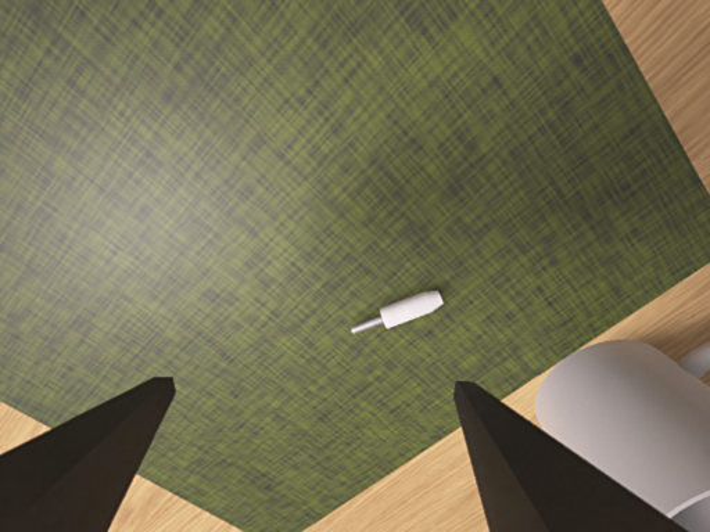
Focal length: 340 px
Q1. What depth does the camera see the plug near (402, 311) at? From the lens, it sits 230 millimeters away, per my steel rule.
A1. 230 millimeters

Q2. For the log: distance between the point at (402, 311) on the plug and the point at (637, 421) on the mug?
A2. 154 millimeters

